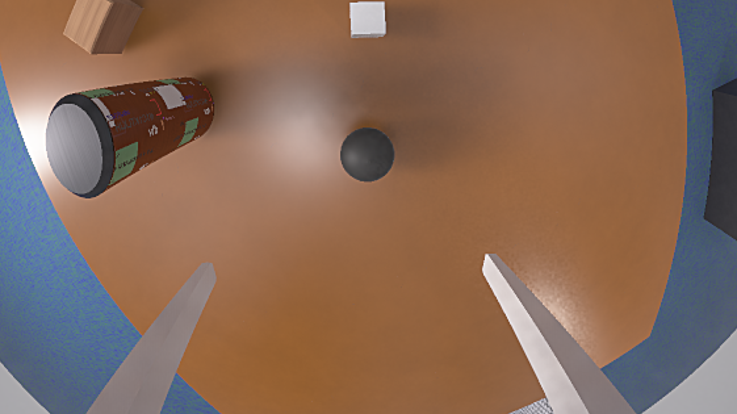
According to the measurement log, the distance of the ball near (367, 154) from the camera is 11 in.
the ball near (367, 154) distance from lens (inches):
11
